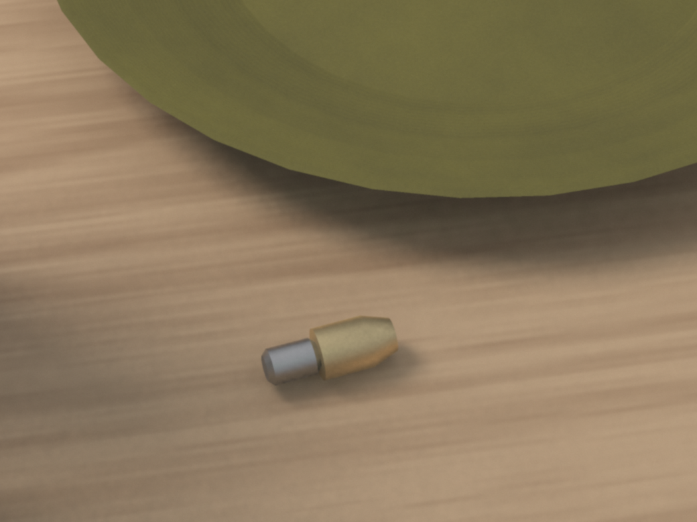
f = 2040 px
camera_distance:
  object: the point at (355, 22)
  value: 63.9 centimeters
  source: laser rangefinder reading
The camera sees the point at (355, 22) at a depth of 63.9 centimeters.
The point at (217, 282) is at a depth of 57.6 centimeters.
